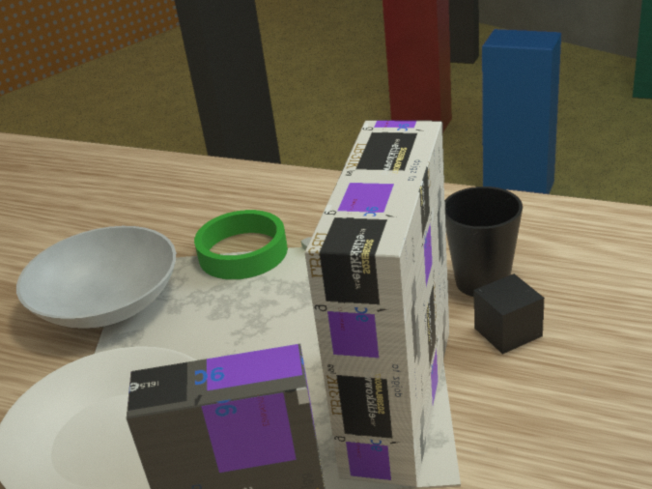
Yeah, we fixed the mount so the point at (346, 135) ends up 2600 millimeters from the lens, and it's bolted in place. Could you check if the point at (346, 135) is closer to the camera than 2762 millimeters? yes
